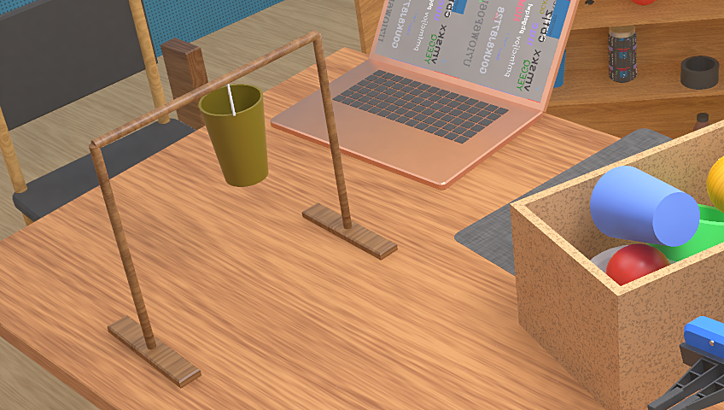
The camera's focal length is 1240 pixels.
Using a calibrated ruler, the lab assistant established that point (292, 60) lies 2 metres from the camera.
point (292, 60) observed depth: 2 metres
